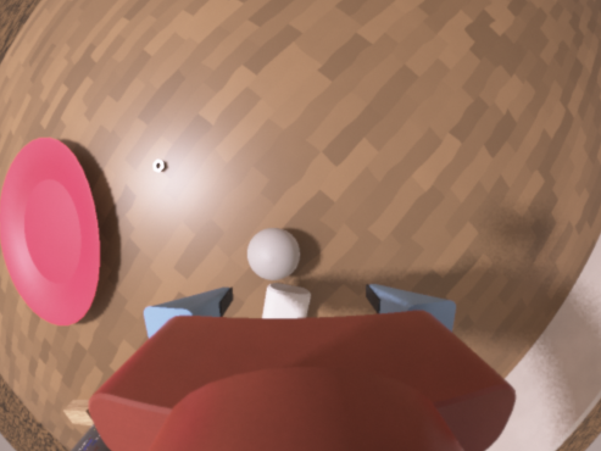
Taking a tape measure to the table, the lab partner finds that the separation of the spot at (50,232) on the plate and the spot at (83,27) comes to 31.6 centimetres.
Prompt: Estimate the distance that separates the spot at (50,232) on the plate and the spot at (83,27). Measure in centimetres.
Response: 31.6

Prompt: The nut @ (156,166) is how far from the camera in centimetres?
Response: 27.6

